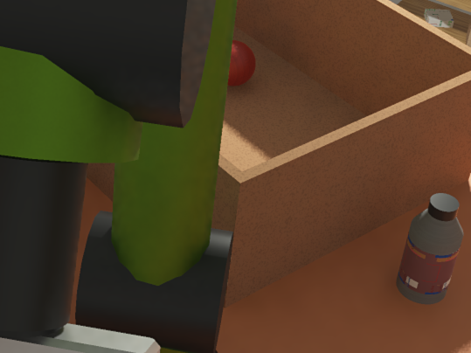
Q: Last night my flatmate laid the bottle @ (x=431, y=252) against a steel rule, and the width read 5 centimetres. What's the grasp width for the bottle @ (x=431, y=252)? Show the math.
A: Physical span ≈ 5.0 cm, as given
There's nothing to calculate: the width is 5.0 cm.
